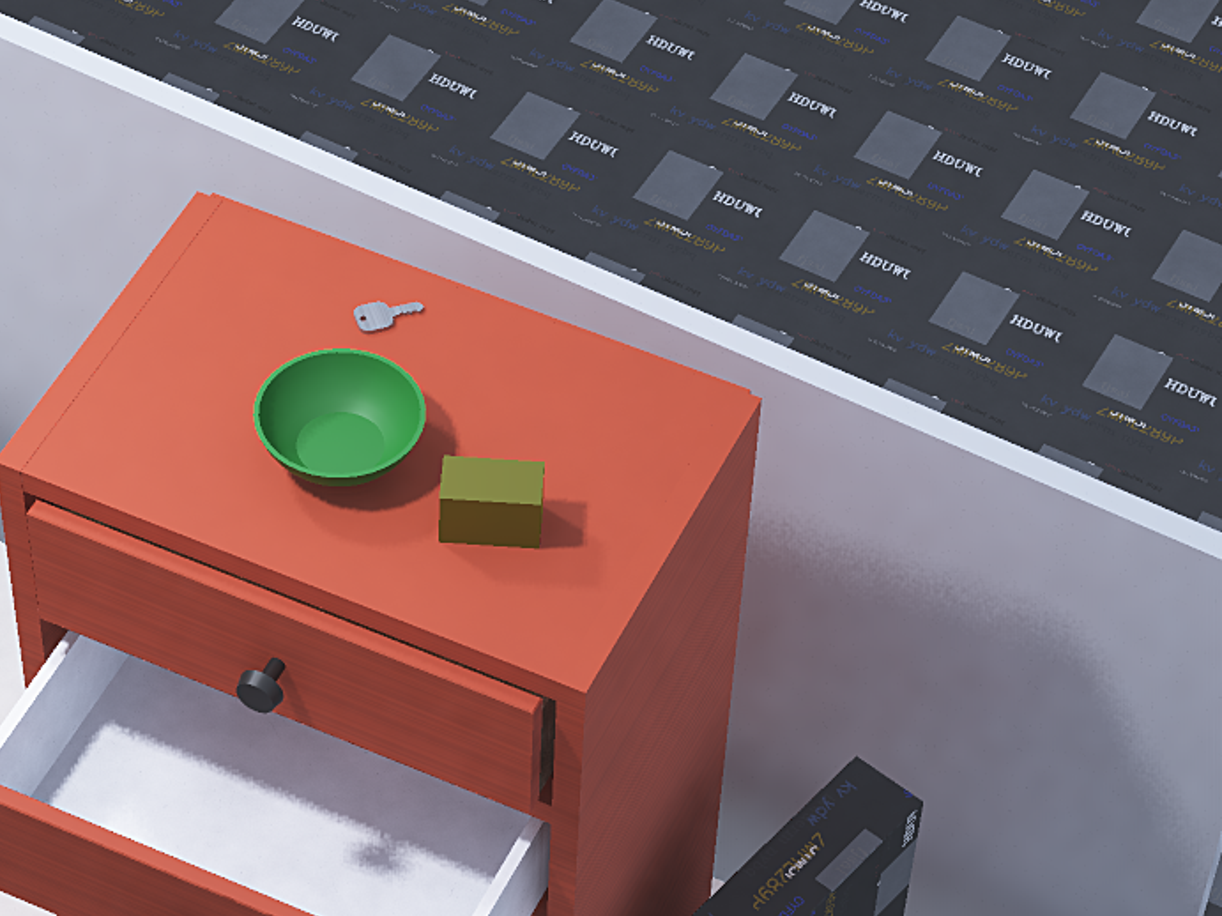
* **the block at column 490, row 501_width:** 0.06 m.
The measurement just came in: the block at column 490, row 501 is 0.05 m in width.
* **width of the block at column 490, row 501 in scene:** 0.05 m.
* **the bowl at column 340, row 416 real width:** 0.09 m.
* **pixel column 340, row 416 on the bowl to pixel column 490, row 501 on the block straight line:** 0.11 m.
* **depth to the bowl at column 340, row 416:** 1.95 m.
